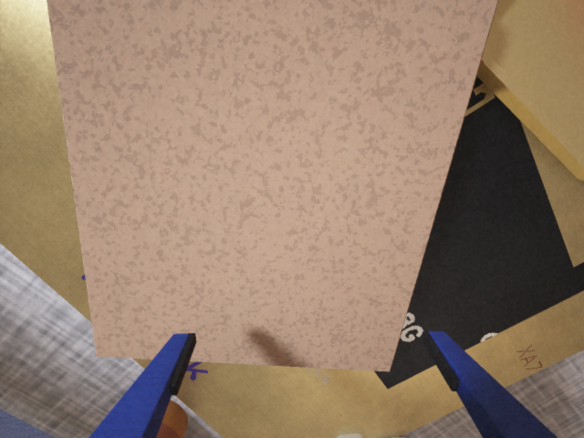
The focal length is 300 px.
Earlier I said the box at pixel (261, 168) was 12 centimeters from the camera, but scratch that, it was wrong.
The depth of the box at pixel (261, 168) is 11.2 centimeters.
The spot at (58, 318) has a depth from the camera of 16.8 centimeters.
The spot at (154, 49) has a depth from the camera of 9.7 centimeters.
